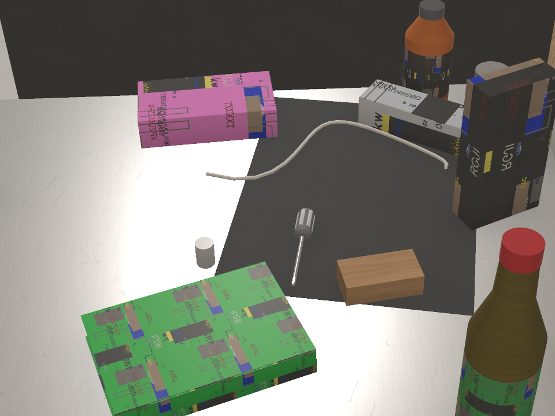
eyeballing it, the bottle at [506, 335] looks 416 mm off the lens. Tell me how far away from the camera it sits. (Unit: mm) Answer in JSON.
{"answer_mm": 709}
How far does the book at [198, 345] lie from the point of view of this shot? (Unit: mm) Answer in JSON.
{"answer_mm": 881}
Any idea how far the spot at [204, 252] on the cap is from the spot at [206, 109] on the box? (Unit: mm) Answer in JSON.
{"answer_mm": 237}
